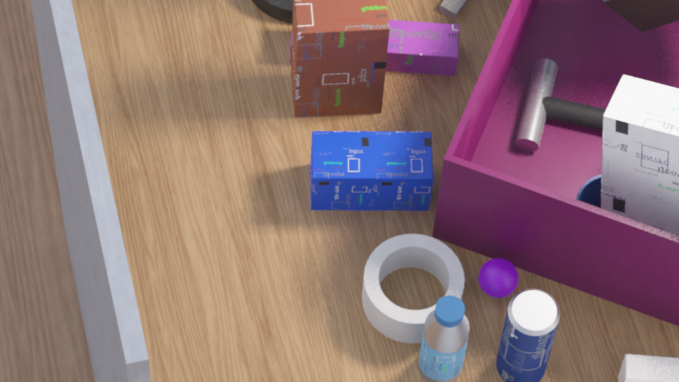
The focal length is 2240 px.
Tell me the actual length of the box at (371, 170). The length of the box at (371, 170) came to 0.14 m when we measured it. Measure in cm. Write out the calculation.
Physical span ≈ 14.0 cm, as given
No estimate is needed, so the answer is 14.0 cm.
